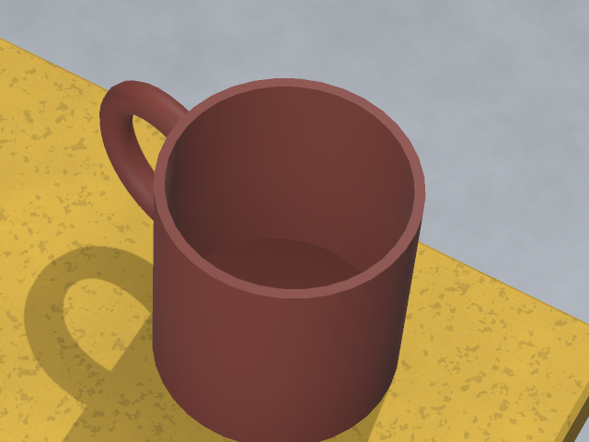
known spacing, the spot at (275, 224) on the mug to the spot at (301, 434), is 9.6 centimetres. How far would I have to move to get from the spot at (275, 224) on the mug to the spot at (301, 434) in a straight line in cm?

It's 9.6 centimetres, as stated.

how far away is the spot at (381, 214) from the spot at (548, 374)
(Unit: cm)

9.8 centimetres

